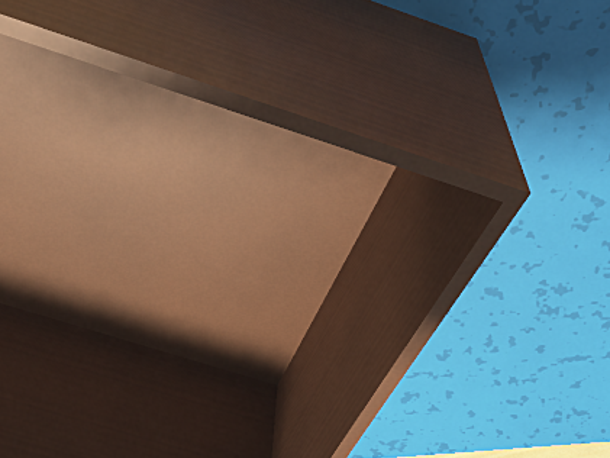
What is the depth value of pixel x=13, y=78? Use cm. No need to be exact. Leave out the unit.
19
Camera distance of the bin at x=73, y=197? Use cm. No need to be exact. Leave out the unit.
21
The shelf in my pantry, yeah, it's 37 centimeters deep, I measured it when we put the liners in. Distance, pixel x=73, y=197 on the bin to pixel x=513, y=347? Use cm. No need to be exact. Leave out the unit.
14
